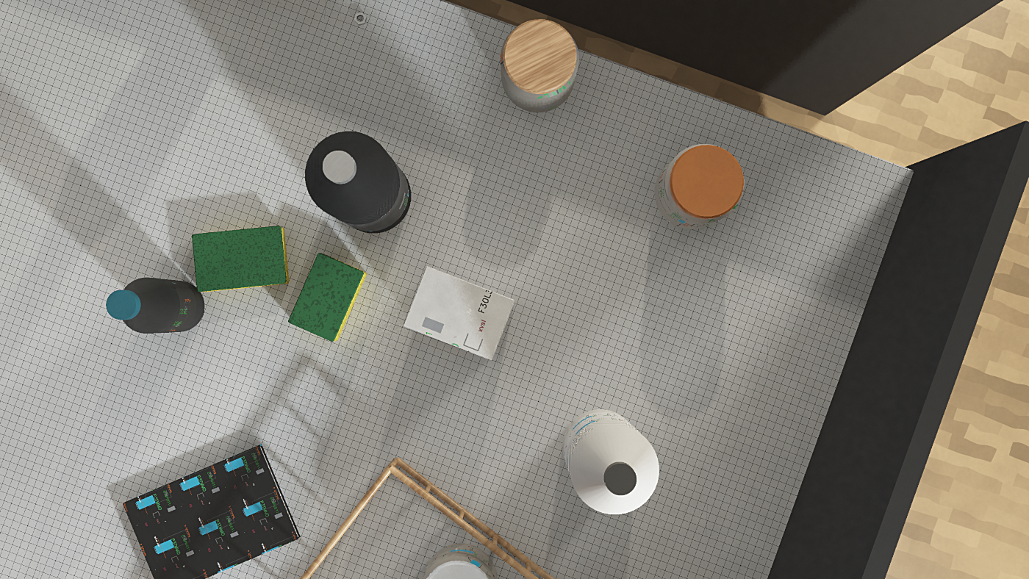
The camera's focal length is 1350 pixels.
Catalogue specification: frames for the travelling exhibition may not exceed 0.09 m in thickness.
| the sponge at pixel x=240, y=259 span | 0.11 m. |
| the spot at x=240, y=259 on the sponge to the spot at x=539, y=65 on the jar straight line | 0.41 m. |
